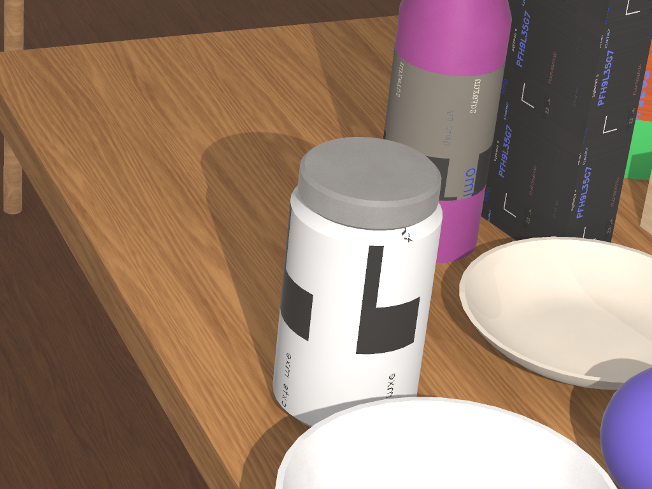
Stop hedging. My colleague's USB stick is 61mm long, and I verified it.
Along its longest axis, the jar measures 127mm.
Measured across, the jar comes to 69mm.
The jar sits 815mm from the camera.
